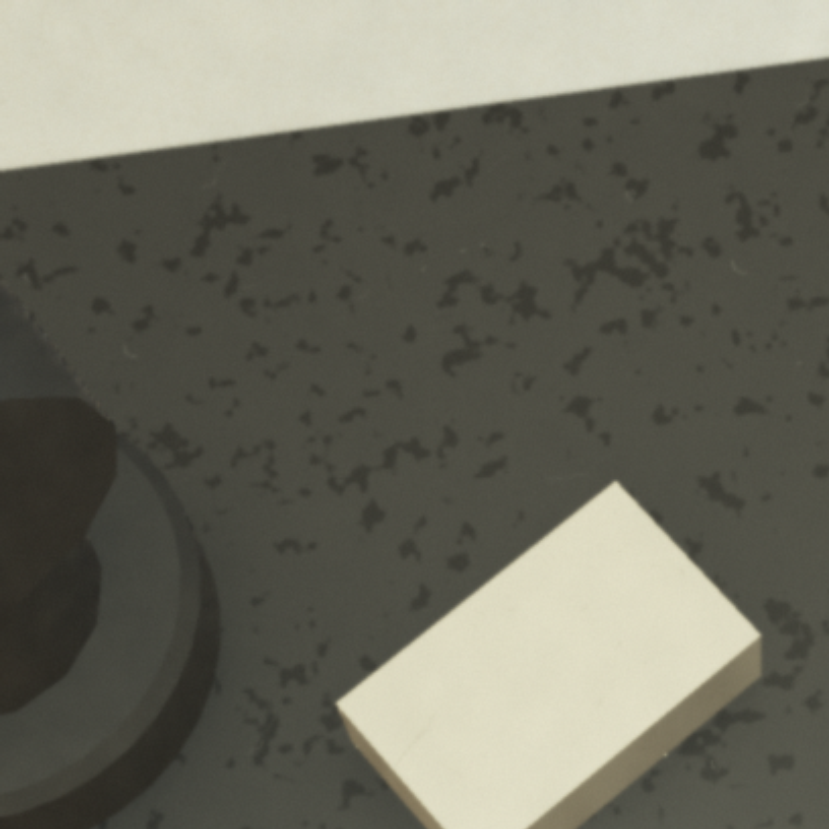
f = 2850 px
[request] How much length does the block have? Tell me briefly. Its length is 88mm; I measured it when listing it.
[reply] The longest visible dimension of the block is 88mm.
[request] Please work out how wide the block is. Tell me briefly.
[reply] The width of the block is 59mm.
